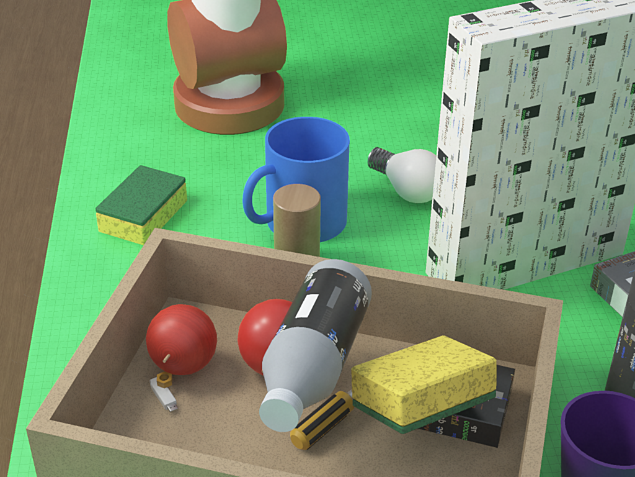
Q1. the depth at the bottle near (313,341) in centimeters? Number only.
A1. 81.9

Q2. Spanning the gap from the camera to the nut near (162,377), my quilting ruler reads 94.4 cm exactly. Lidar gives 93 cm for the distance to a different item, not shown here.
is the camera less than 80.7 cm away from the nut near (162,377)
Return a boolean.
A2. False

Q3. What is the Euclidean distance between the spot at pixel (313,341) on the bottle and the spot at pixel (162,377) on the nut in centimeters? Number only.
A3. 18.7

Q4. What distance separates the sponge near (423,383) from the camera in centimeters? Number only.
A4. 82.9

